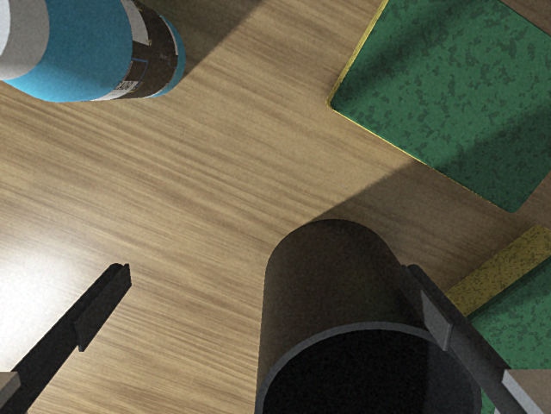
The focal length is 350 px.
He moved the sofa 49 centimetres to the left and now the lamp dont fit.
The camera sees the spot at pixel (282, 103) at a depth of 19.1 centimetres.
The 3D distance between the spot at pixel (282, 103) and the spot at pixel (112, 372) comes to 22 centimetres.
